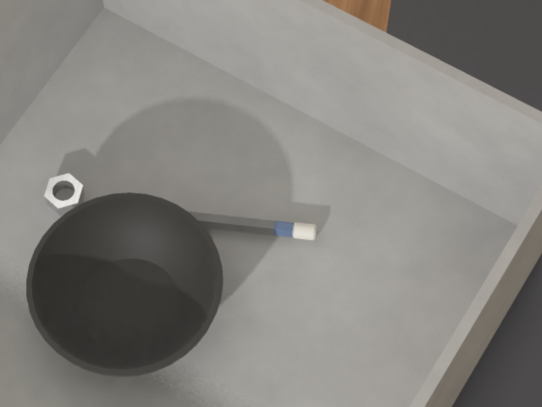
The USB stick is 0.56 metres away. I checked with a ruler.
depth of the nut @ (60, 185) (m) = 0.947
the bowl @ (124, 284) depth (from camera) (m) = 0.922
